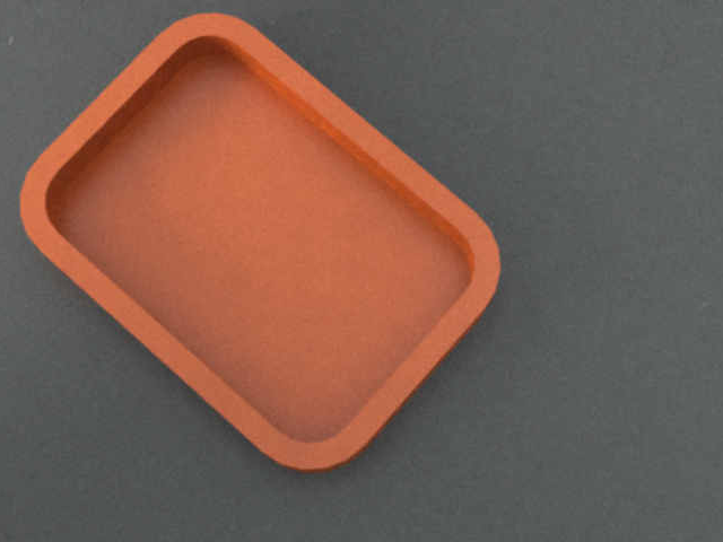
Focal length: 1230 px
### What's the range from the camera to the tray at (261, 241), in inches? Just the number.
14

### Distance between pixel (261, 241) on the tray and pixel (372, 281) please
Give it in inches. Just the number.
1.3

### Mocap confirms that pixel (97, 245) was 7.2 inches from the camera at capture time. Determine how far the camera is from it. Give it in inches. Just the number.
7.2

